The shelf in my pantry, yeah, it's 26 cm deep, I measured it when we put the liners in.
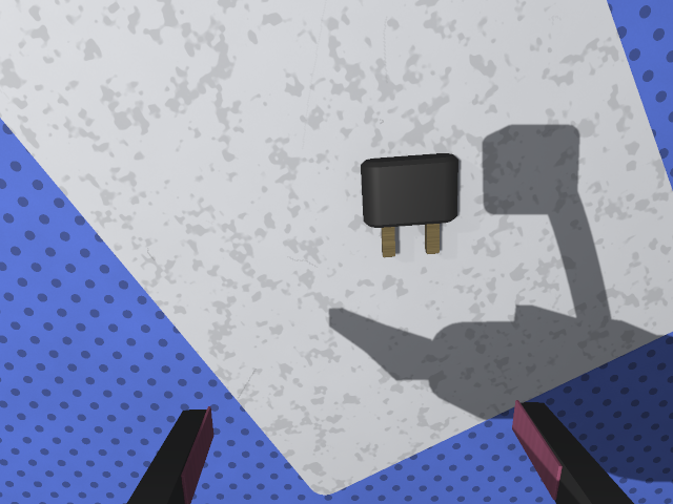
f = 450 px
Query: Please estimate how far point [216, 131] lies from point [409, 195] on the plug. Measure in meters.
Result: Approximately 0.096 m
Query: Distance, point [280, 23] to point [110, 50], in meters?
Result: Approximately 0.077 m
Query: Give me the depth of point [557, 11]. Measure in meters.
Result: Approximately 0.2 m
